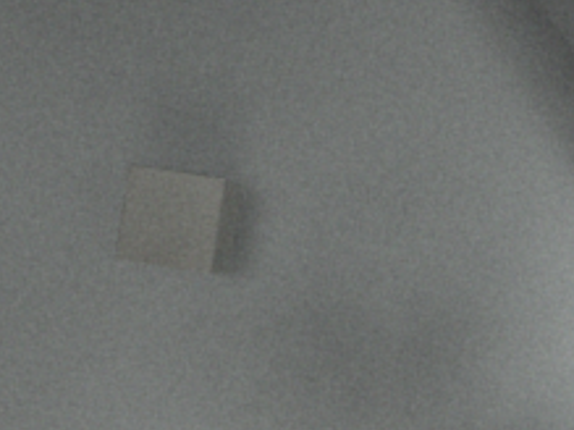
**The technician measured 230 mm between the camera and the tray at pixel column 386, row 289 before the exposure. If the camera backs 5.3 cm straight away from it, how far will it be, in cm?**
28.3 cm

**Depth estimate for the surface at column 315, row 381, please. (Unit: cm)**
23.1 cm

